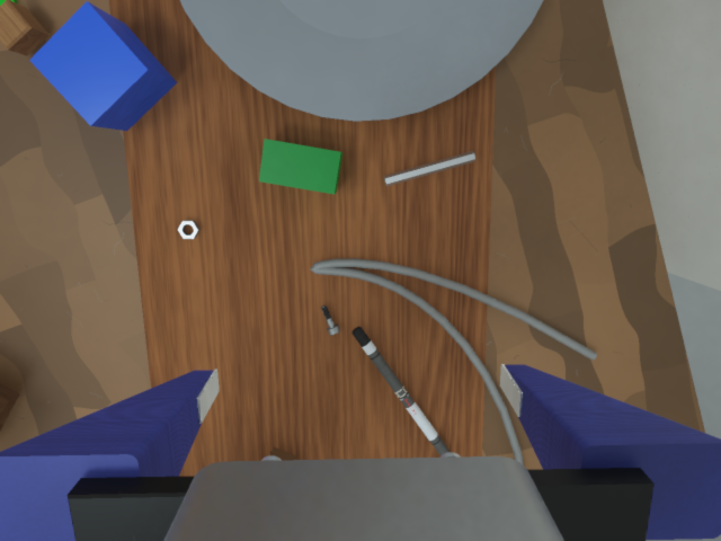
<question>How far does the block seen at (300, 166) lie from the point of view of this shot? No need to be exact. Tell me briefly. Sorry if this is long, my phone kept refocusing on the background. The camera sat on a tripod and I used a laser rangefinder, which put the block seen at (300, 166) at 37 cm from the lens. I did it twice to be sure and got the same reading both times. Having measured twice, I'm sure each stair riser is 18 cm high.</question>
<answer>37 cm, as you mentioned.</answer>
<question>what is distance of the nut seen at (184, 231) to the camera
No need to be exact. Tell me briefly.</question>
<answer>Depth: 41 cm.</answer>
